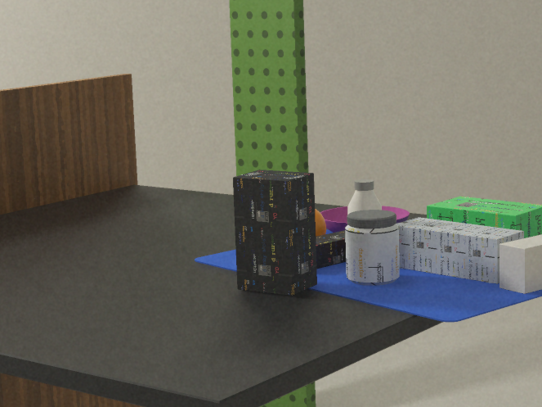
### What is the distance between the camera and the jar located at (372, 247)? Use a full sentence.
Along the camera's viewing axis, the jar located at (372, 247) is 1.94 m out.

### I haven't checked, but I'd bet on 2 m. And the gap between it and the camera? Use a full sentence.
The jar located at (372, 247) sits 1.94 m from the camera.

